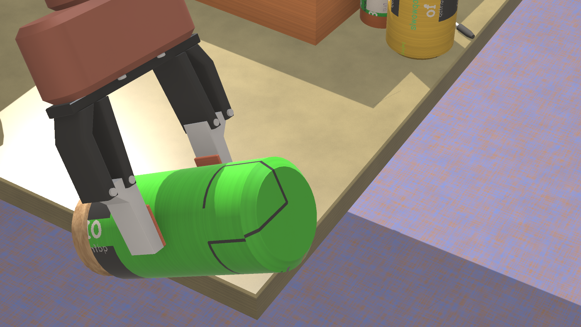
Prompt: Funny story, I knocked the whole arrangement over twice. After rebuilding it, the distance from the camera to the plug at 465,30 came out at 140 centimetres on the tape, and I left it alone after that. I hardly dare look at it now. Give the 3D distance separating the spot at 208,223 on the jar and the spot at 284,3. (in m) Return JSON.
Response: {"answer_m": 0.718}

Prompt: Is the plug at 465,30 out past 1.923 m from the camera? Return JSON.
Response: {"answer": false}

